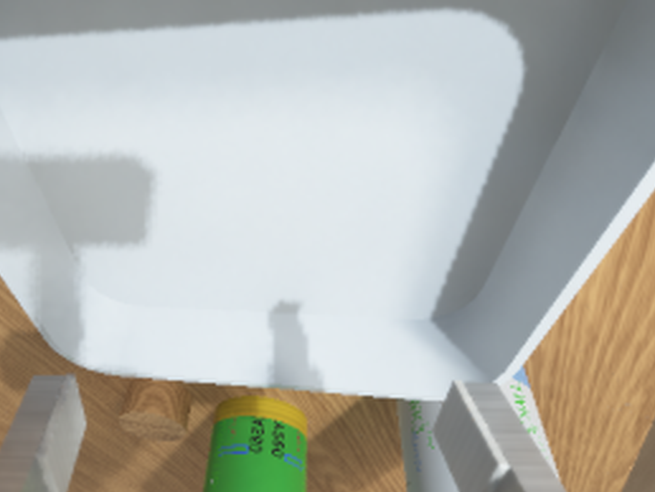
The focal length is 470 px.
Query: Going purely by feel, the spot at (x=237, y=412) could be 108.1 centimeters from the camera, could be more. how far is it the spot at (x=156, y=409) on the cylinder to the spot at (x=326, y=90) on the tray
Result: I'd say 23.1 centimeters.
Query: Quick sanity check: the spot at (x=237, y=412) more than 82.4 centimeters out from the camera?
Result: no
